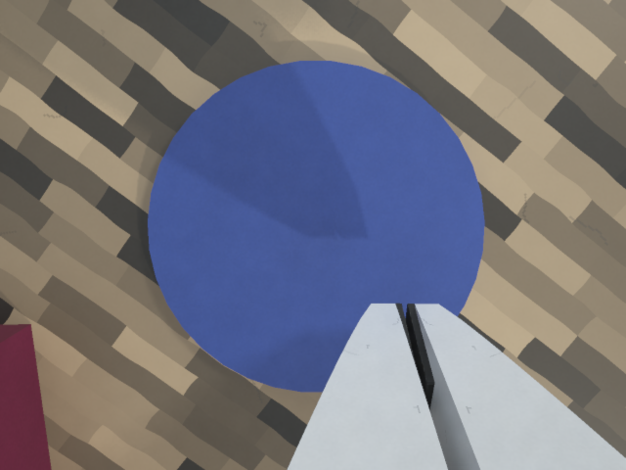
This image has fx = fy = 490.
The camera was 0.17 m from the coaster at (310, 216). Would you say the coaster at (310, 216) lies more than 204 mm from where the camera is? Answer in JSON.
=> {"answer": false}
